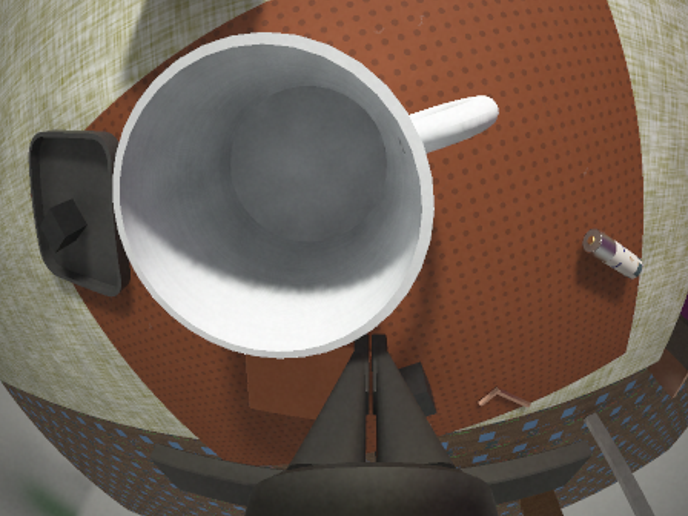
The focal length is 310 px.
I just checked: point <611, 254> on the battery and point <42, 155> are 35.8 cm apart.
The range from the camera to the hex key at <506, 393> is 19 cm.
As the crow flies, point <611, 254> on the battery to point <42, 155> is 35.8 cm.
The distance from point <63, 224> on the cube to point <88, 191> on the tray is 2.5 cm.
